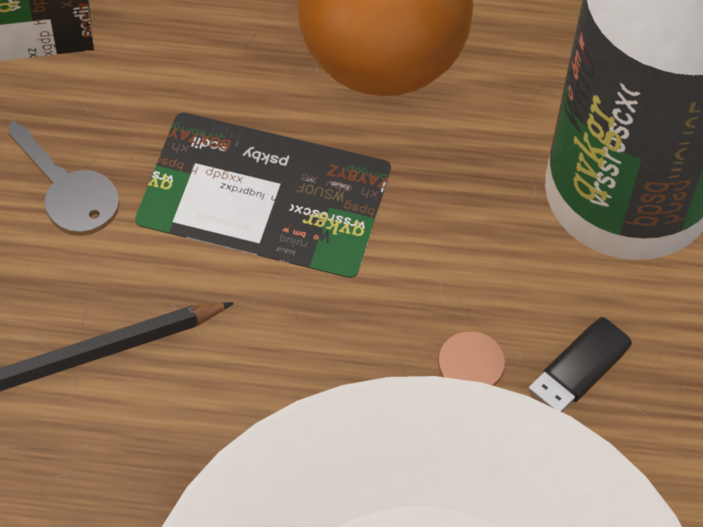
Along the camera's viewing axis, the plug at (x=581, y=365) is 24.6 inches out.
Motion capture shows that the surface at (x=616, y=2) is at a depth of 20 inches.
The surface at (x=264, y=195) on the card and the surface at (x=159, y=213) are 1.4 inches apart.
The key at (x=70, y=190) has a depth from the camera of 24 inches.
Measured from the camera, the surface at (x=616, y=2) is 20 inches away.
